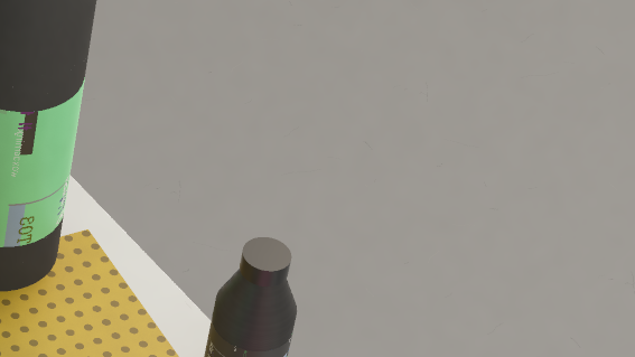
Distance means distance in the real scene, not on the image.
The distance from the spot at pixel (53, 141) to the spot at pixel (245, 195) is 4.6 feet.
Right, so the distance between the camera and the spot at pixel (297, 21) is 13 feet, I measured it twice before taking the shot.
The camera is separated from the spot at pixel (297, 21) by 13 feet.
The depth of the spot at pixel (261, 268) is 7.1 feet.
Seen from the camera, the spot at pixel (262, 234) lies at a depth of 12.1 feet.
